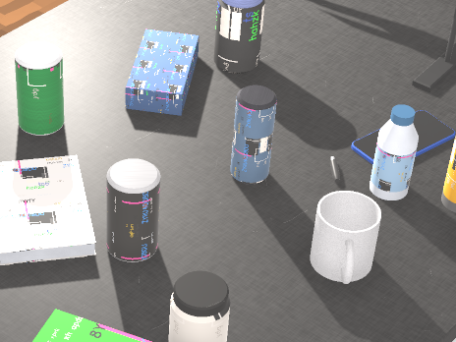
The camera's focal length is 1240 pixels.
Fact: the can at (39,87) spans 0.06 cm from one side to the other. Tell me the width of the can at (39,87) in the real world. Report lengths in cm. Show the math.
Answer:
0.06 cm can't be right, so I'll go by the picture.
Distance: about 171.8 cm
Edge pixels: (16, 89), (63, 87)
Span in pixels = sqrt((63 - 16)^2 + (89 - 87)^2) = 47 px
Real span = distance * span in pixels / focal length = 171.8 * 47 / 1240 = 6.5 cm
